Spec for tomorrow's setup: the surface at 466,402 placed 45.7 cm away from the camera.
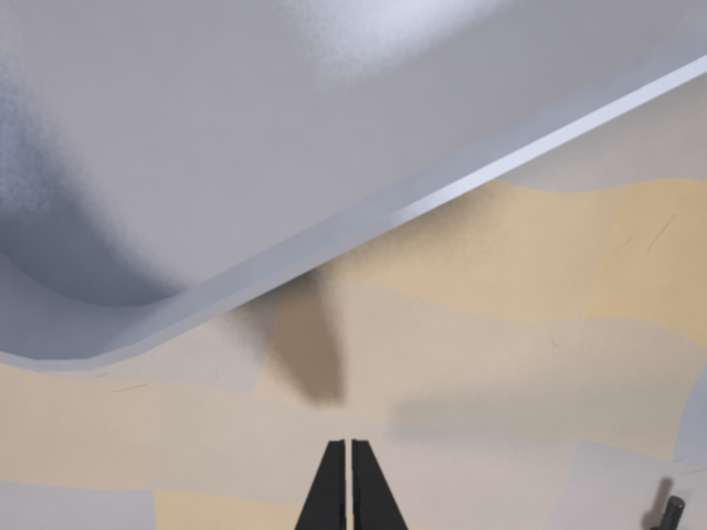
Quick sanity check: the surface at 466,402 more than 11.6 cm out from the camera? Yep.
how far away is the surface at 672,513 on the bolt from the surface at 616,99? I'd say 15.3 cm.
